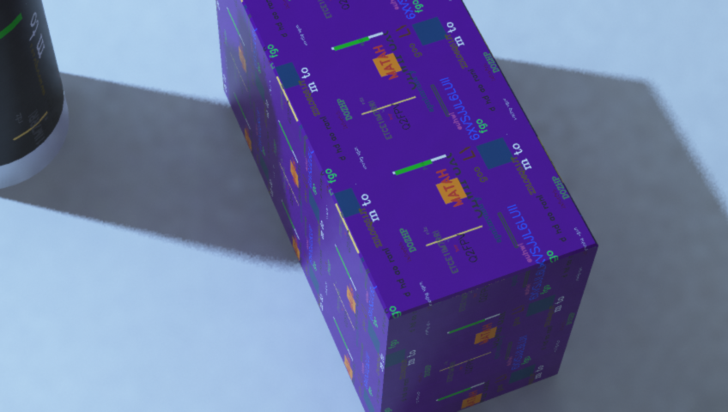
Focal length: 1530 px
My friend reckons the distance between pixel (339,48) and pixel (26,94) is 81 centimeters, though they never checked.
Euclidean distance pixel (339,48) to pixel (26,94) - 12.2 centimeters
